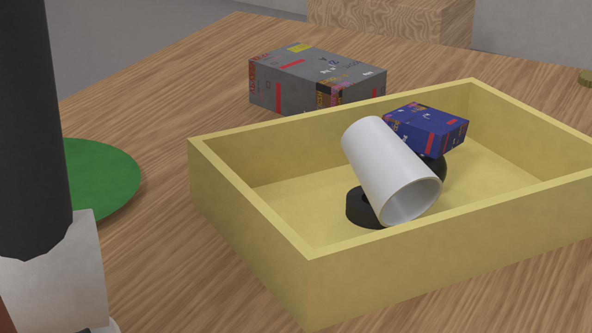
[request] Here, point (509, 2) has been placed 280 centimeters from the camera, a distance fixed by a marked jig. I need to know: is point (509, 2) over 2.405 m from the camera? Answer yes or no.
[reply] Yes
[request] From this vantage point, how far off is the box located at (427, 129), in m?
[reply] 0.757 m
